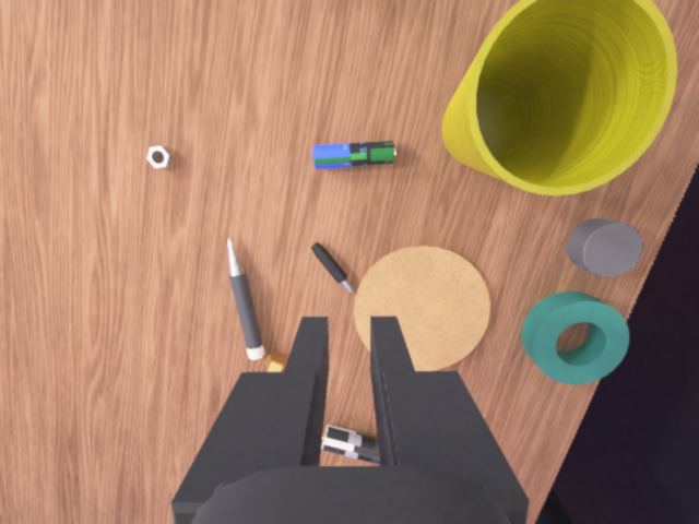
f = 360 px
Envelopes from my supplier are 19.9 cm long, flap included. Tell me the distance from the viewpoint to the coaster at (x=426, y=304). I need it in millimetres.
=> roughly 251 millimetres
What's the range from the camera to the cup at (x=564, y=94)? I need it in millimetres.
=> roughly 176 millimetres
